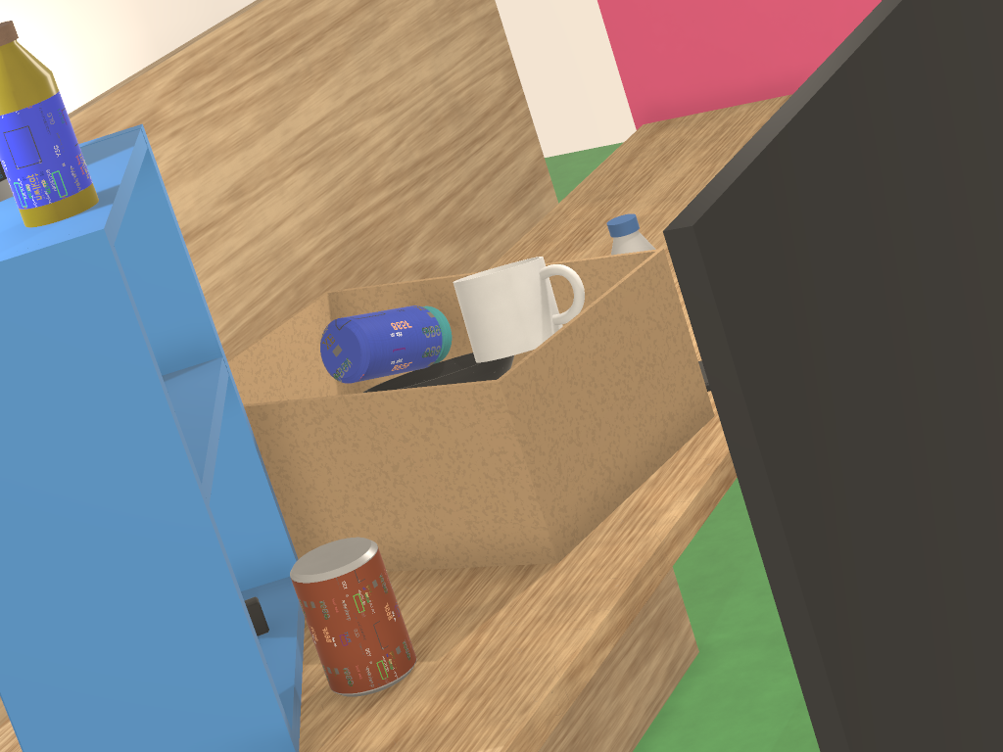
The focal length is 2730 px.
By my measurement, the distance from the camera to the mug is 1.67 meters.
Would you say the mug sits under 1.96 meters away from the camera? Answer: yes
